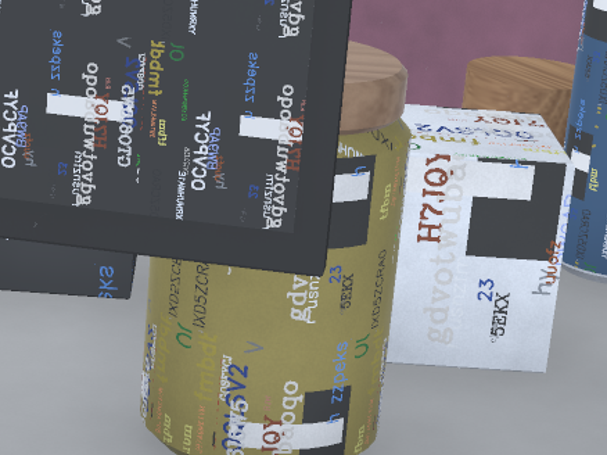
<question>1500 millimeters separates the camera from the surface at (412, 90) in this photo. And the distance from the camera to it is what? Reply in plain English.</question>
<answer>From what you told me, 1500 millimeters.</answer>
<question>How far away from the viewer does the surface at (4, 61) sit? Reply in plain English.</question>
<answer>It's 579 millimeters away.</answer>
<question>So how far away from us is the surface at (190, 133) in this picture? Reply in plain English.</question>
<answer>Depth: 579 millimeters.</answer>
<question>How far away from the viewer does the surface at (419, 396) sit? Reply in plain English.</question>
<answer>The depth is 739 millimeters.</answer>
